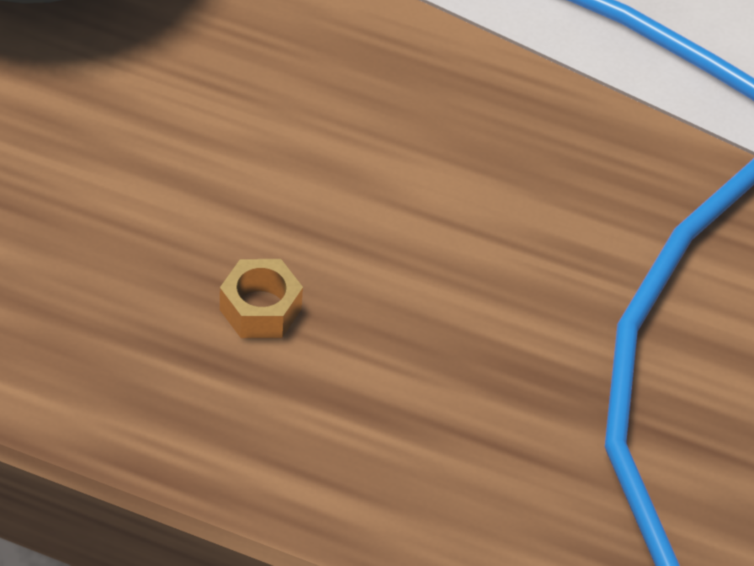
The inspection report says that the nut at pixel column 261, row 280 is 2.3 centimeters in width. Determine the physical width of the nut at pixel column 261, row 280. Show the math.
True size ≈ 2.3 cm, as given
So the width is 2.3 cm.
